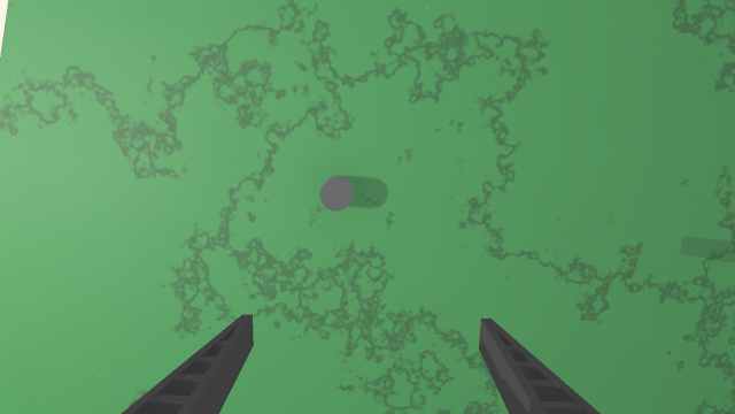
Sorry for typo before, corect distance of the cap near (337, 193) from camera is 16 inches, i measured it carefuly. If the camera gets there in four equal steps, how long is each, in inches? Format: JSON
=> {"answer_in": 4}
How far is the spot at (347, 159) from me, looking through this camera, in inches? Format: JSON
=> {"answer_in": 17.2}
